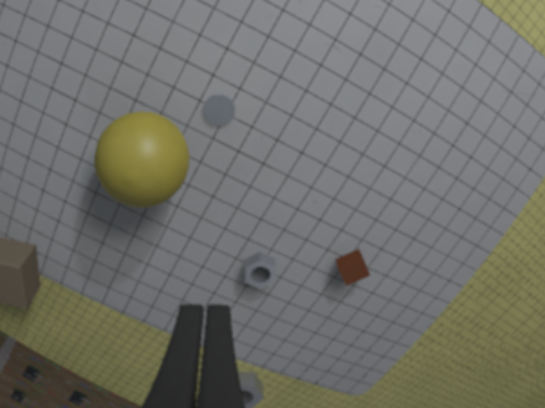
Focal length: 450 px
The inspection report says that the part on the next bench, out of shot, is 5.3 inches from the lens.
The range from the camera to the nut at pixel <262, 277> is 15 inches.
